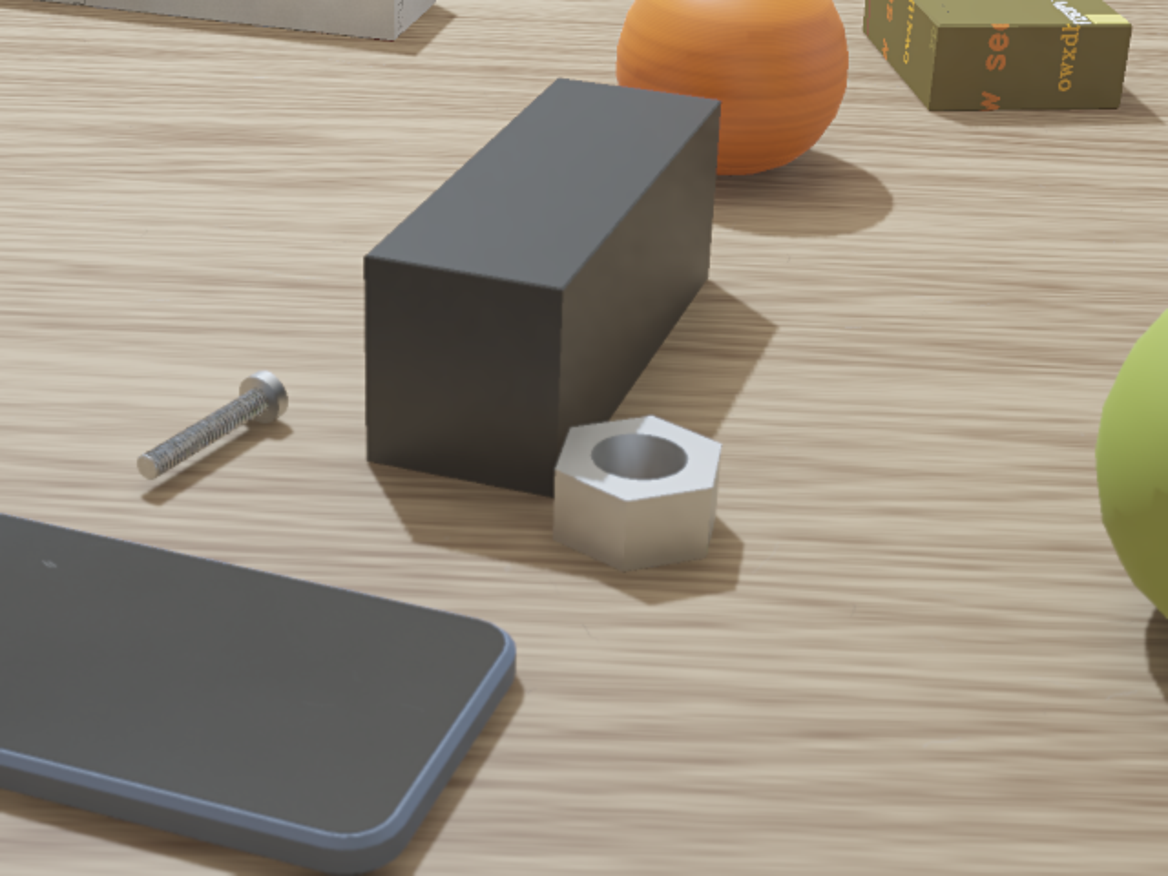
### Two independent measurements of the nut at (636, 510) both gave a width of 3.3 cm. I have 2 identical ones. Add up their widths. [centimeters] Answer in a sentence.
It works out to 6.6 centimetres.

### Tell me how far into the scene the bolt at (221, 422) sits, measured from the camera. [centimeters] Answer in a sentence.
That's 46 centimetres.

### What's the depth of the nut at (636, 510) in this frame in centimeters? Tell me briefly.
41.9 centimetres from the camera.

